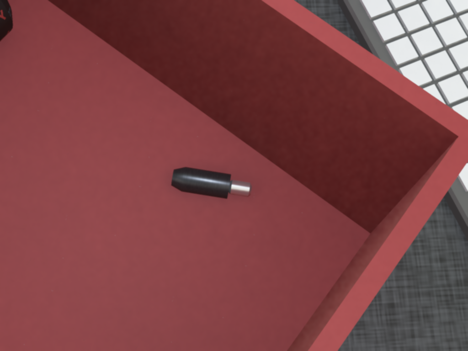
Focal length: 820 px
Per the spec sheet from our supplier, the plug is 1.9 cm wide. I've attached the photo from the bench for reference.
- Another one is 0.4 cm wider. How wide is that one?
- 2.3 cm
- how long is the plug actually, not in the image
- 6.2 cm
